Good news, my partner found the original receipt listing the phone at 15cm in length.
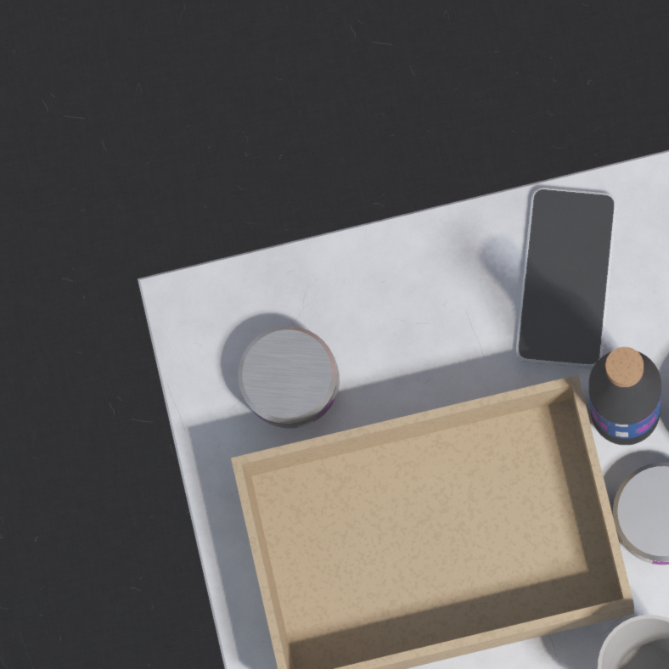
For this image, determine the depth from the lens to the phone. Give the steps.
Real size = 15.0 cm (as stated)
Edges: (557, 364), (574, 190)
Apparent size = sqrt((574 - 557)^2 + (364 - 190)^2) = 175 px
Focal length ≈ 3190 px
Distance = focal length * real size / apparent size = 3190 * 15.0 / 175 = 273.4 cm
